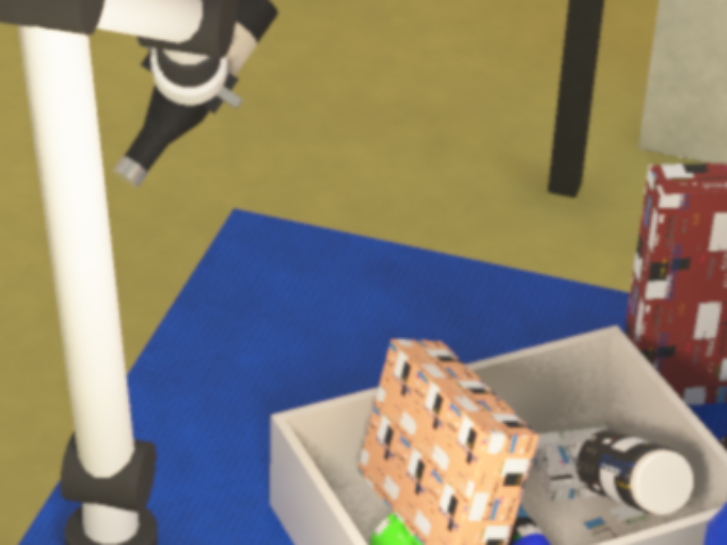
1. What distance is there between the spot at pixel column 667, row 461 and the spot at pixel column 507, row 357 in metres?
Around 0.23 m, point to point.
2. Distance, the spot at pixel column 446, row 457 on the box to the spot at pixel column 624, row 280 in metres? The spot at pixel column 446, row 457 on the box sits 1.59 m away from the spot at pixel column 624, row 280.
You said it's 1.59 m.
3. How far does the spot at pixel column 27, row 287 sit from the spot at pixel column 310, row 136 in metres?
It comes to 0.63 m.
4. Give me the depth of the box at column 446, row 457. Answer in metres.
The depth is 1.91 m.
